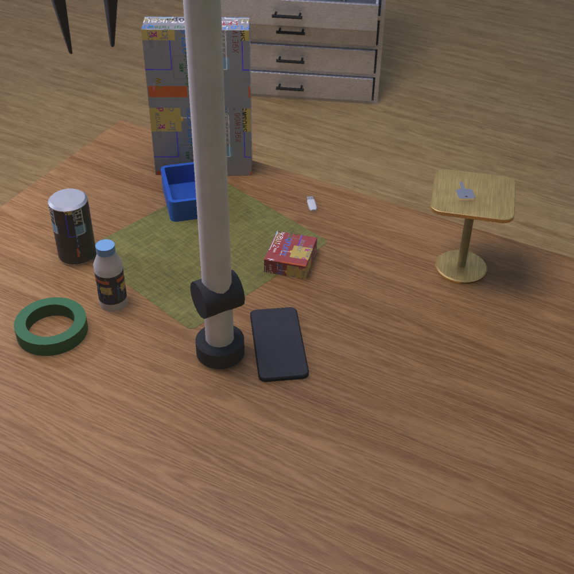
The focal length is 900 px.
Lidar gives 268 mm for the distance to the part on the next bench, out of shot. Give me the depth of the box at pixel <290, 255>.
1545 mm
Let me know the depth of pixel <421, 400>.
1329 mm
